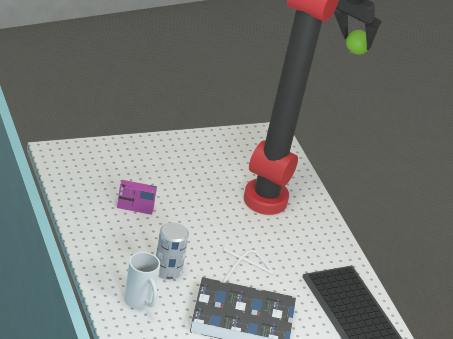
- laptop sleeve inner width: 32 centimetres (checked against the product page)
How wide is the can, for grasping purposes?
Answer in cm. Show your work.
Depth ≈ 324.7 cm
Opposite edges: (157, 248), (185, 253)
Span in the image = √((185 − 157)² + (253 − 248)²) = 28 px
Focal length ≈ 1440 px
Real span = depth × span in the image ÷ focal length = 324.7 × 28 ÷ 1440 = 6.3 cm
